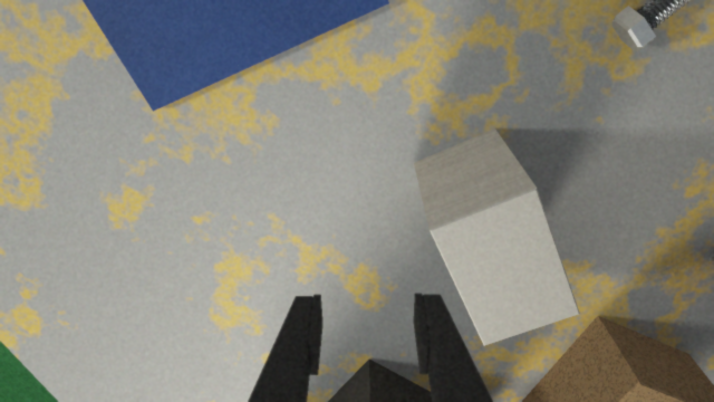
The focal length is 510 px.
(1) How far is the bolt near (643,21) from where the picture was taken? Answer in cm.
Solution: 18.8 cm
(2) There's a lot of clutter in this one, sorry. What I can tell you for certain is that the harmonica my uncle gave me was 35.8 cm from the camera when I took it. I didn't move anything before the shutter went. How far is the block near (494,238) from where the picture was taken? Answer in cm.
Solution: 17.9 cm
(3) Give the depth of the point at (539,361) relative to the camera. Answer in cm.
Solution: 28.7 cm
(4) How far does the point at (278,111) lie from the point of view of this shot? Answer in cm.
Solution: 22.1 cm
